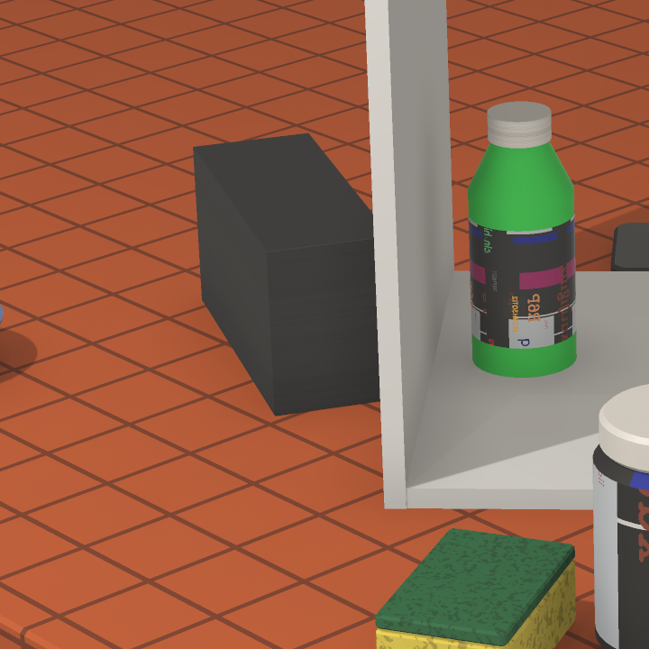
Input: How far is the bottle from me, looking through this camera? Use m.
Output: 1.67m
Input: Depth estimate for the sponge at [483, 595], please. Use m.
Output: 1.43m
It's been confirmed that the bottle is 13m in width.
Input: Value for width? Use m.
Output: 13m can't be right. It looks like about 0.05m.
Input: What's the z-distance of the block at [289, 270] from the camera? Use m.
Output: 1.66m
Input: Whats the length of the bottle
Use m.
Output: 0.13m
